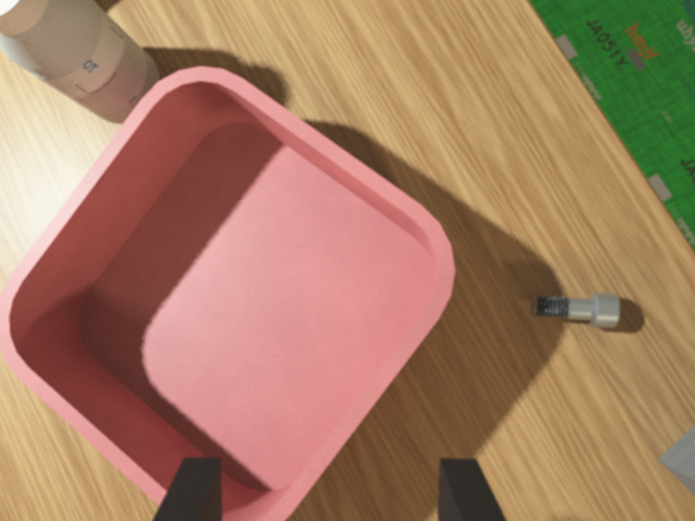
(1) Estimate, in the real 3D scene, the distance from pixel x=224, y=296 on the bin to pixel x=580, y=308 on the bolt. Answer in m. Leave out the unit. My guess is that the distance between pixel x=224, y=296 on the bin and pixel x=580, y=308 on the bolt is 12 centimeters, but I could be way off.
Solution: 0.166
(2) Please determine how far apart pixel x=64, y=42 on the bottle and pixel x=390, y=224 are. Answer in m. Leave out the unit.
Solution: 0.161
